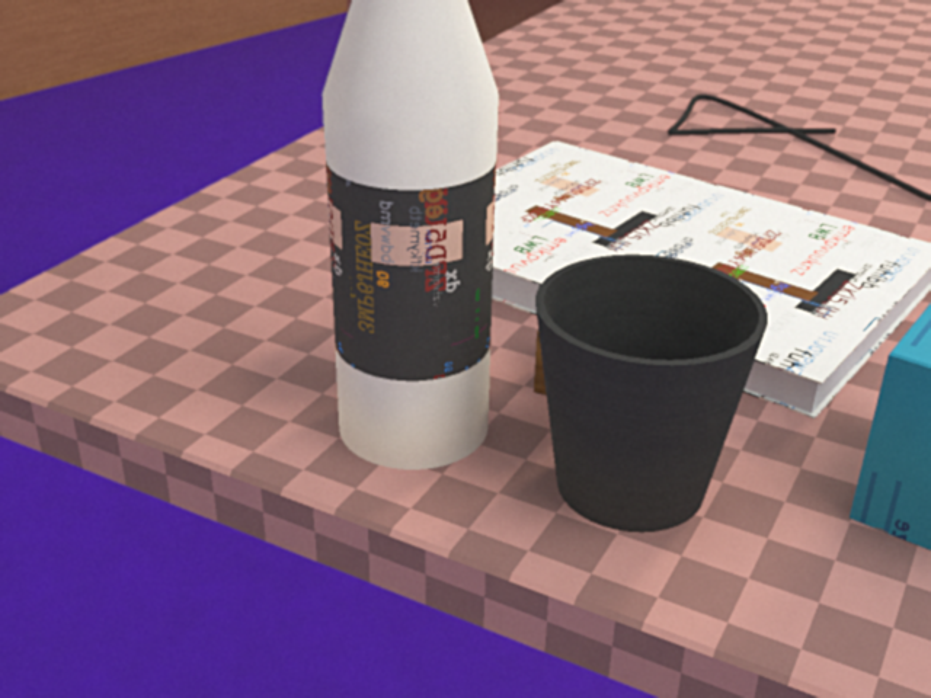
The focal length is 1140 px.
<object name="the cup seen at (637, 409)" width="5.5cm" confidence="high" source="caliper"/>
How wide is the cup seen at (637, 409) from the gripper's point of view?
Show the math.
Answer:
True size = 5.5 cm (from the question)
No estimate is needed, so the answer is 5.5 cm.
